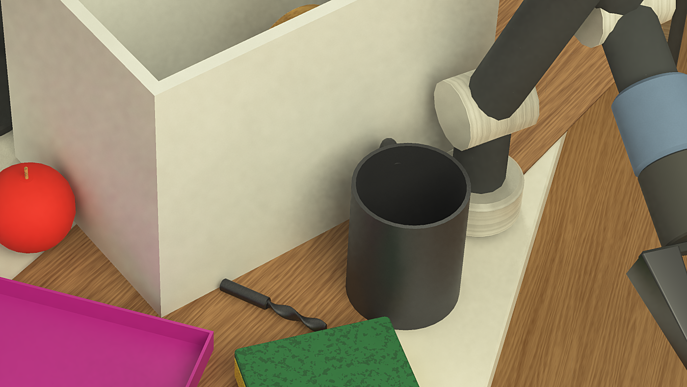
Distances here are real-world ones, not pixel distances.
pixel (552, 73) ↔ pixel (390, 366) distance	0.36 m.
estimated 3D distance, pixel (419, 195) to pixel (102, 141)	0.24 m.
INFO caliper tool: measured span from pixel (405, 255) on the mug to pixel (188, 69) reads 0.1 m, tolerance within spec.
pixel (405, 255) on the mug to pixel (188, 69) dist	0.1 m.
